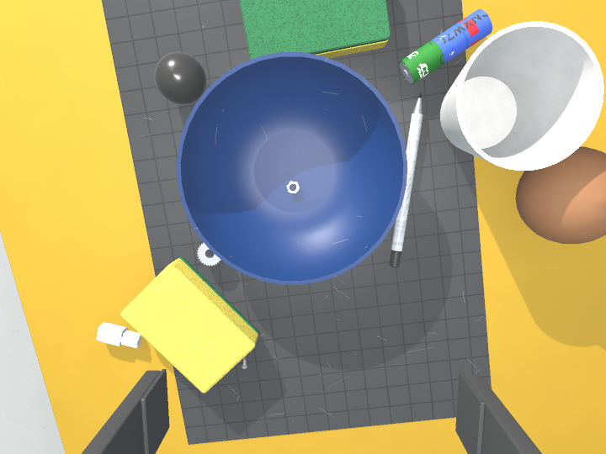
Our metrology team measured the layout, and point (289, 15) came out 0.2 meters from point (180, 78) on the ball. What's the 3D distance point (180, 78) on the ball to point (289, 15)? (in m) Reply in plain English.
Using the given value, 0.2 meters.
